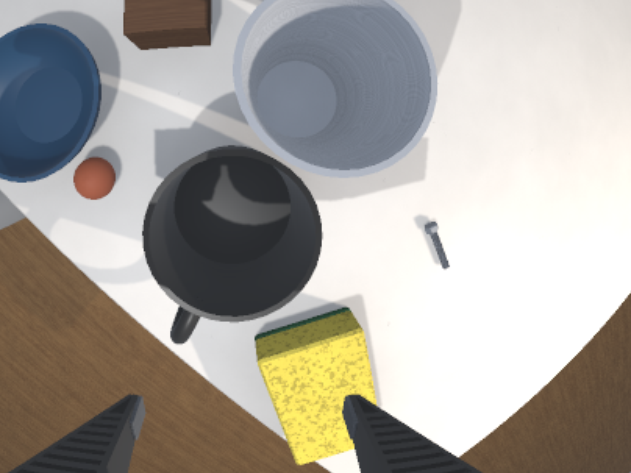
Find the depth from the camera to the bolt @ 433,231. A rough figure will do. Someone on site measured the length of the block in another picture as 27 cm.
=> 27 cm
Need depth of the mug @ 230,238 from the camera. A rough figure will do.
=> 24 cm
